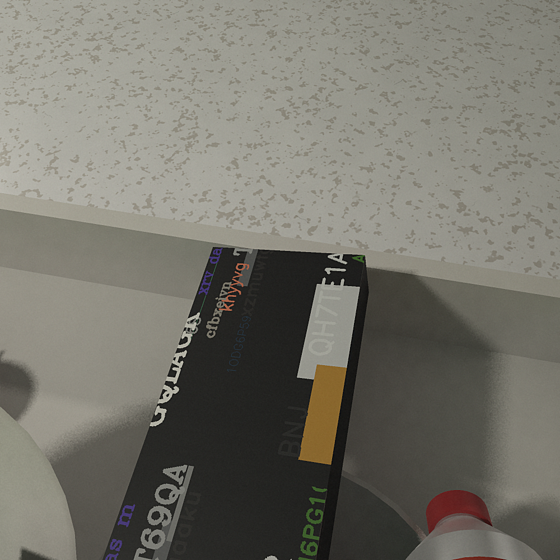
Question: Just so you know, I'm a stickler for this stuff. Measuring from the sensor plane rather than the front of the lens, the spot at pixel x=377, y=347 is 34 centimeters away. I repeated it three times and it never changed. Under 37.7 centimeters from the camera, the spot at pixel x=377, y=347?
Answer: Yes

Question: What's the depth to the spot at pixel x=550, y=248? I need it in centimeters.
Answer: 38.8 centimeters.

